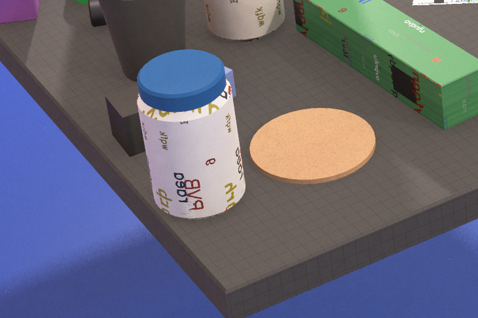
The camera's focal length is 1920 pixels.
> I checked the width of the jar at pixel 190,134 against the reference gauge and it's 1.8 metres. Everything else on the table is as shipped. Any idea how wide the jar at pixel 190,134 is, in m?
That 1.8 metres doesn't fit this picture. I'd estimate 0.07 metres.
